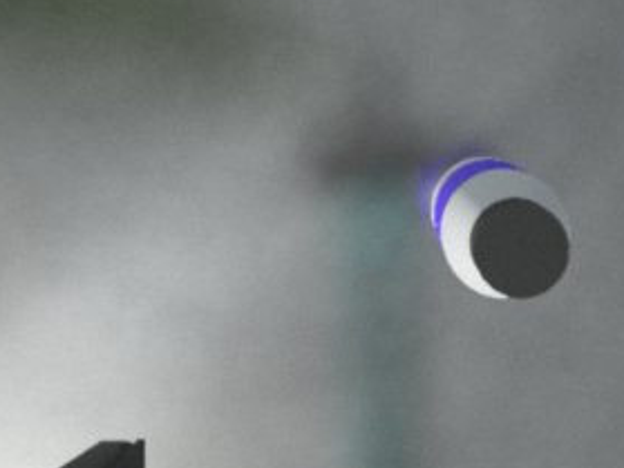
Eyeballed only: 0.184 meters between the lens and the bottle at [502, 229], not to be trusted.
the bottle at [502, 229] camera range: 0.247 meters
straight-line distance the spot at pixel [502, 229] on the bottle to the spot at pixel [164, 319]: 0.167 meters
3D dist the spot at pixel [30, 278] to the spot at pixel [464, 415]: 0.192 meters
